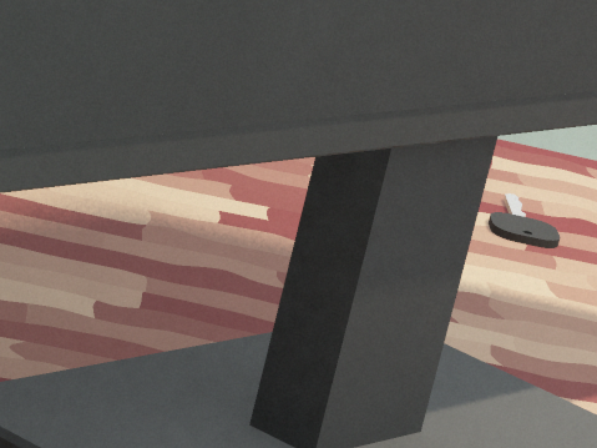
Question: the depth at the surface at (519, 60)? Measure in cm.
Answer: Roughly 95.8 centimeters from the viewpoint.

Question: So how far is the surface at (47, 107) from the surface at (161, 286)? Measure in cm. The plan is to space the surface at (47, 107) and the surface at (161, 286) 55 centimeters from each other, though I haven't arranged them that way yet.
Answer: roughly 33 centimeters

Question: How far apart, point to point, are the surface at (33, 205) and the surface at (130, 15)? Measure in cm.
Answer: About 37.5 centimeters, straight-line.

